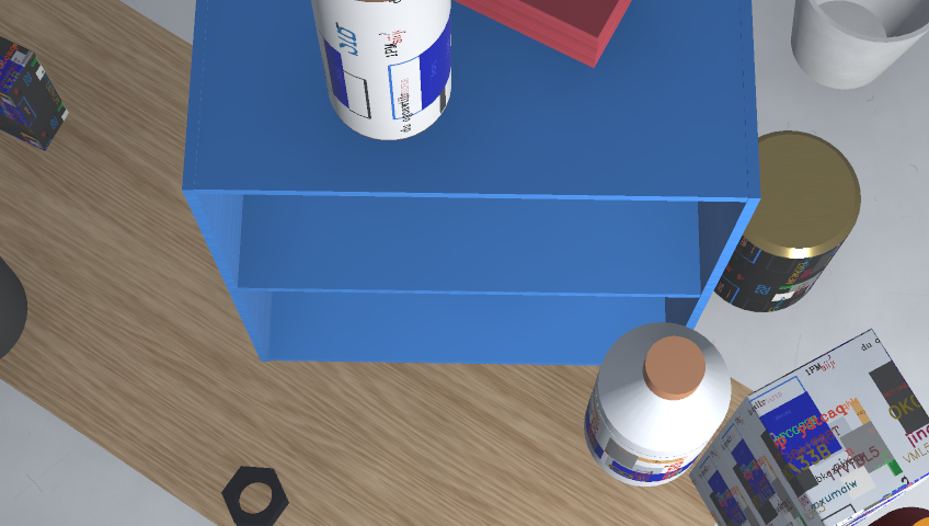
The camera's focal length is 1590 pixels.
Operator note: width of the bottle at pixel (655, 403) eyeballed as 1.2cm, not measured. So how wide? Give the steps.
Distance: about 82.8 cm
Edge pixels: (601, 367), (708, 441)
Size in the image = sqrt((708 - 601)^2 + (441 - 367)^2) = 130 px
True size = distance * size in the image / focal length = 82.8 * 130 / 1590 = 6.8 cm
